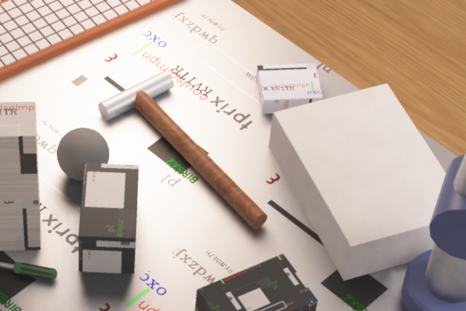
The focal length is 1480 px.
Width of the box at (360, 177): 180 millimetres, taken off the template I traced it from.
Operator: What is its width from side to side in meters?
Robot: 0.18 metres.
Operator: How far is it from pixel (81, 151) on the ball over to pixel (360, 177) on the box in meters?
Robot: ~0.36 metres.
